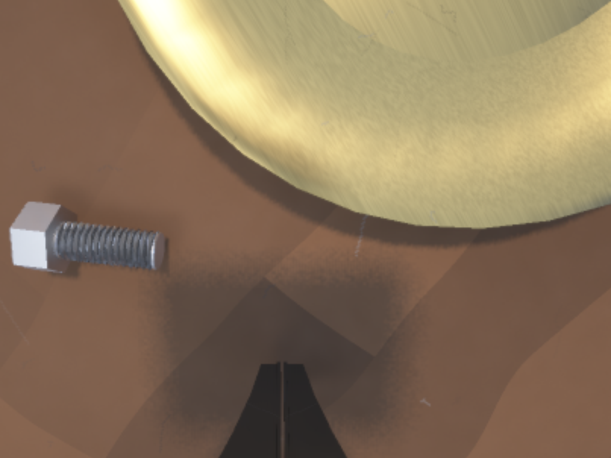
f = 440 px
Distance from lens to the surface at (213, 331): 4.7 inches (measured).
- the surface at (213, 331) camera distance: 4.7 inches.
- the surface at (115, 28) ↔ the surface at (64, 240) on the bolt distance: 2 inches.
